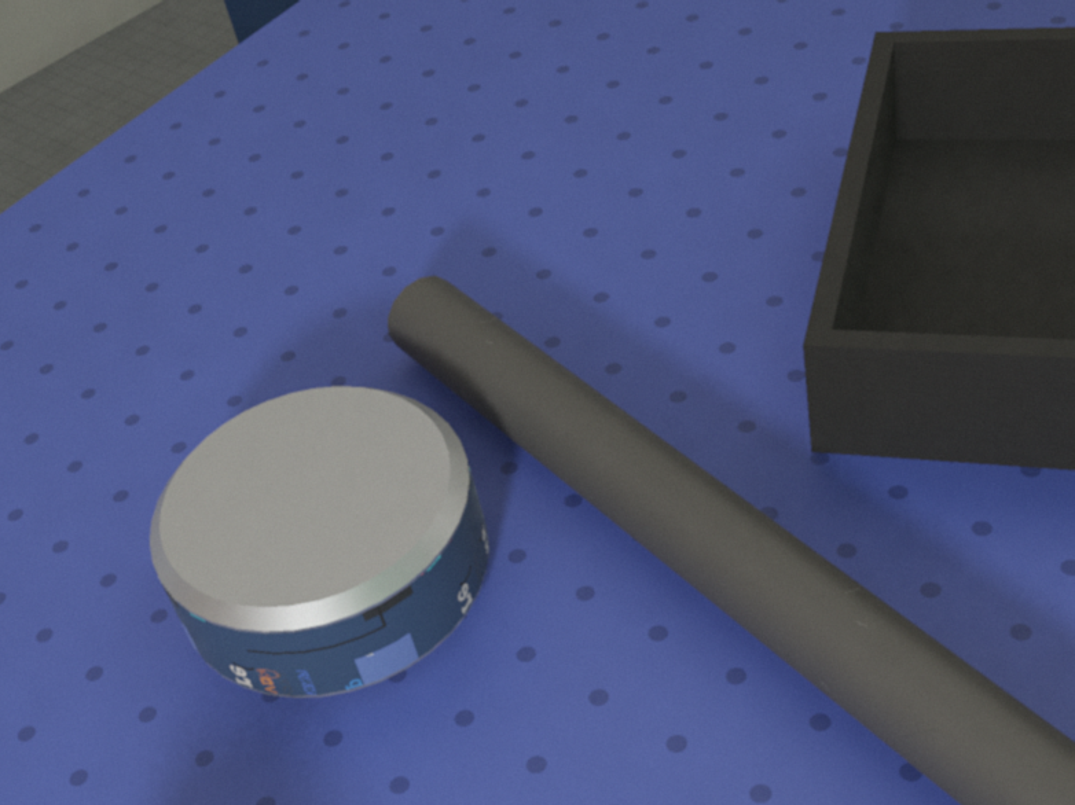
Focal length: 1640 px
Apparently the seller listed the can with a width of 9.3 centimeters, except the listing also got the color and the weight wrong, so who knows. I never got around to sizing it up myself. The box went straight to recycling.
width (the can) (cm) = 8.1
